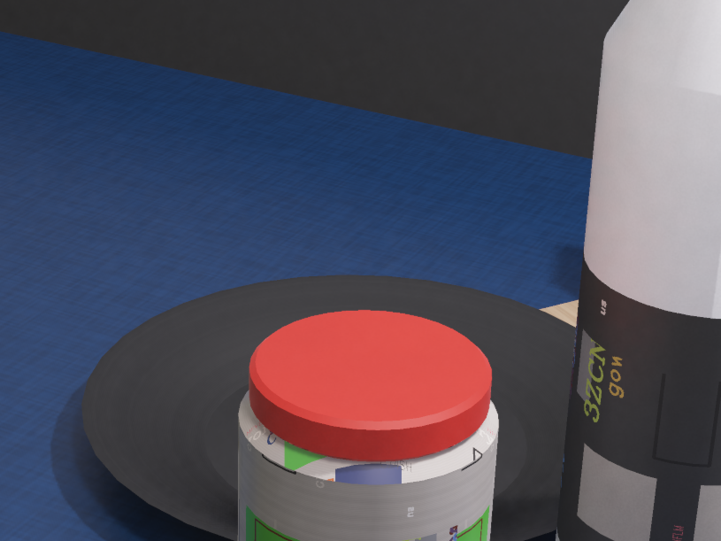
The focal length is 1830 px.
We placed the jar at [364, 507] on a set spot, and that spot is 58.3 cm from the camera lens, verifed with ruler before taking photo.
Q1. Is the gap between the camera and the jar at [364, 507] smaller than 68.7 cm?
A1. Yes.

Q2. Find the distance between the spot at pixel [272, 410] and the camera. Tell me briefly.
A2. The range from the camera to the spot at pixel [272, 410] is 58.9 cm.

